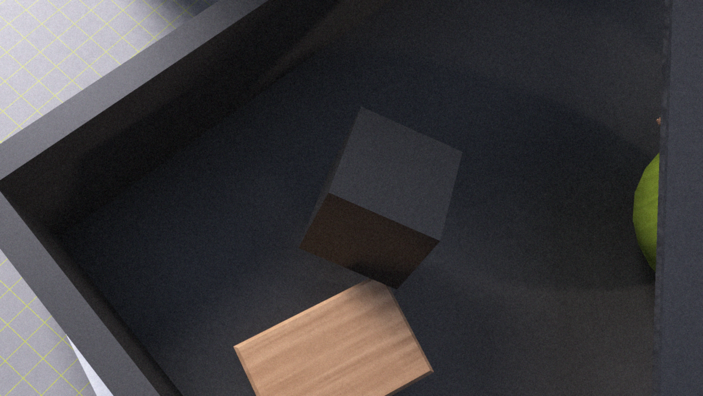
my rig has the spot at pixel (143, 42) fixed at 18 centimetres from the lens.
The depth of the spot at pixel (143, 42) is 18 centimetres.
